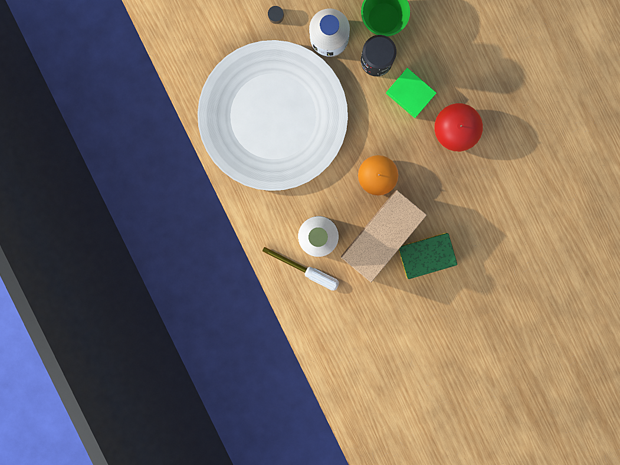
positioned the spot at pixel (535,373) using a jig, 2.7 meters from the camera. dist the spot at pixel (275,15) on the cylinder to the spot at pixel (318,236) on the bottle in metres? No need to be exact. I get 0.5 meters.
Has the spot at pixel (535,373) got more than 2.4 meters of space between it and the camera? Yes
